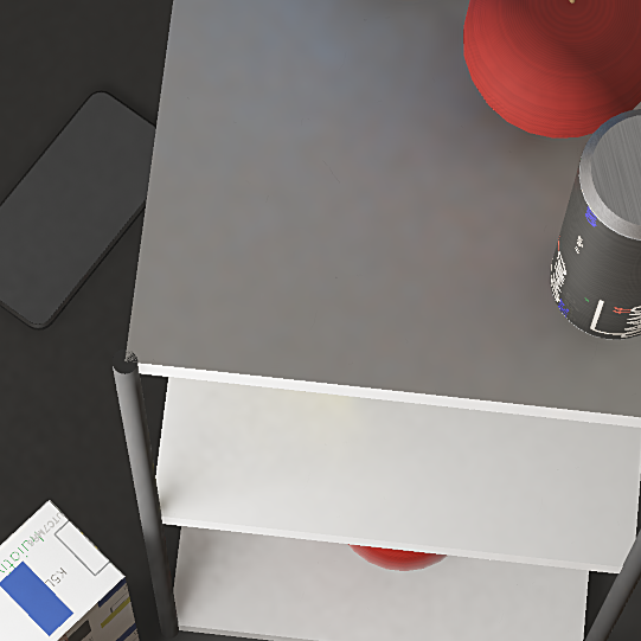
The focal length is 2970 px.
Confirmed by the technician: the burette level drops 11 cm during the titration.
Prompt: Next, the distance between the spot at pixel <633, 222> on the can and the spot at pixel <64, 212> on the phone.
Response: 76.5 cm.

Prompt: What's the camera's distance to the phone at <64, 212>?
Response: 182.2 cm.

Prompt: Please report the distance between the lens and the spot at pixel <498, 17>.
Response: 120.5 cm.

